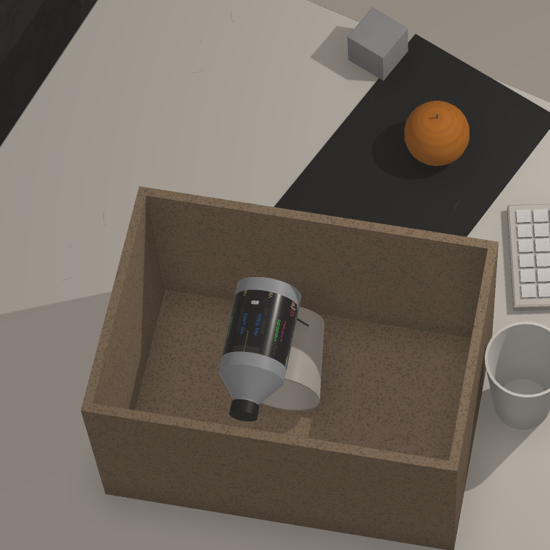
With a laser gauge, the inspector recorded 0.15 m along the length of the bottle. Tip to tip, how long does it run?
Using the given value, 0.15 m.
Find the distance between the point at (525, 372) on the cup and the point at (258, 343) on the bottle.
Straight line: 0.31 m.
